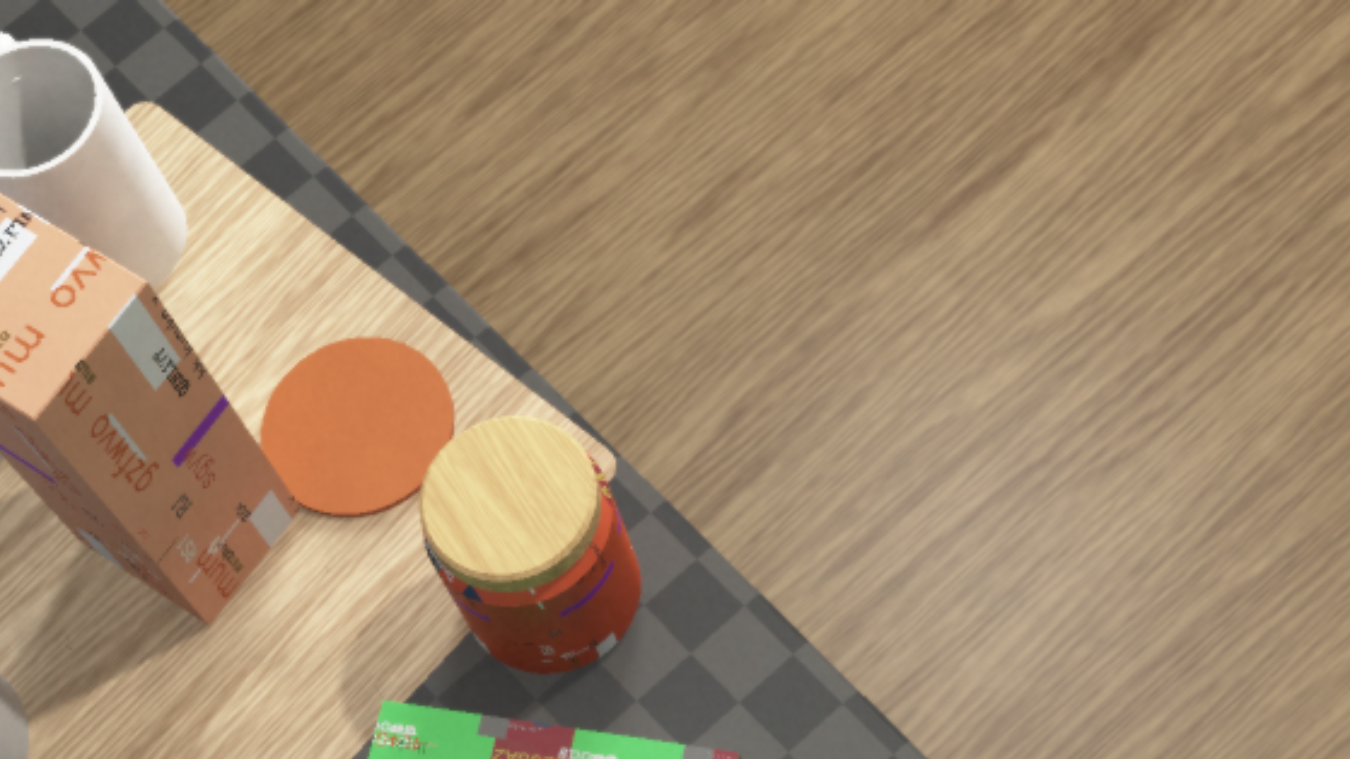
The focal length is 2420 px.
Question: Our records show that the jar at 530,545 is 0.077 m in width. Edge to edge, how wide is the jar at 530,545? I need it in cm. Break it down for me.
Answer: Actual size ~ 7.7 cm (as stated)
Answer: 7.7 cm
